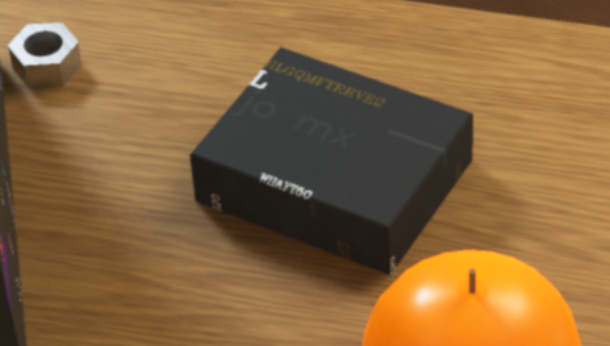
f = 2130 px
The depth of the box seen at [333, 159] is 0.831 m.
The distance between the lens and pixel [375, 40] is 0.922 m.
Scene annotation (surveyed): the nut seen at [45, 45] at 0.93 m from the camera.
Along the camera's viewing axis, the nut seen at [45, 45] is 0.93 m out.
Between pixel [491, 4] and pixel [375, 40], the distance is 1.98 m.
